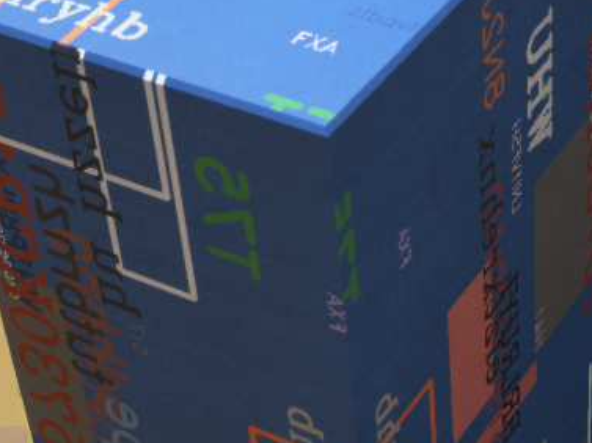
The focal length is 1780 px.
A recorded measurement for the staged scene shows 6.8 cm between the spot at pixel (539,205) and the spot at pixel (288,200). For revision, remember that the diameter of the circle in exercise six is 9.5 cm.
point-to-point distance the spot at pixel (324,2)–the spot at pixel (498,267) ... 5.9 cm
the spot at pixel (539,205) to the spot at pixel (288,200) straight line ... 6.8 cm
